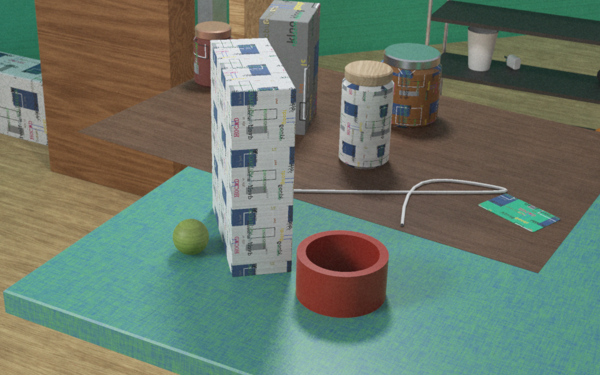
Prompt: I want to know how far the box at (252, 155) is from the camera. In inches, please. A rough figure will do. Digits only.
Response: 39

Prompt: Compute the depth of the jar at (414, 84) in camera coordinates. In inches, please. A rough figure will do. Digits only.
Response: 55

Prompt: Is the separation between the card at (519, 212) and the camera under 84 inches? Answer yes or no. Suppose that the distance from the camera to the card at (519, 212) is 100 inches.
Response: No.

